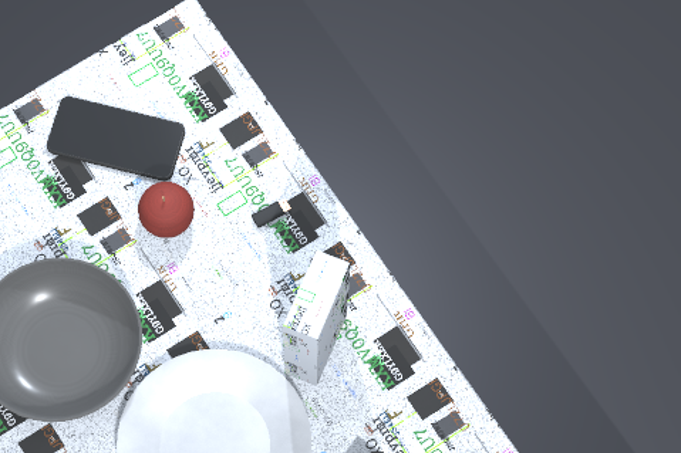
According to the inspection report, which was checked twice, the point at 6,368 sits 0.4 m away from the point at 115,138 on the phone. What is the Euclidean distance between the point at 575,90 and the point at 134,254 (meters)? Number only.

1.32

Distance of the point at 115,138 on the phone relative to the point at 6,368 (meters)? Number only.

0.4

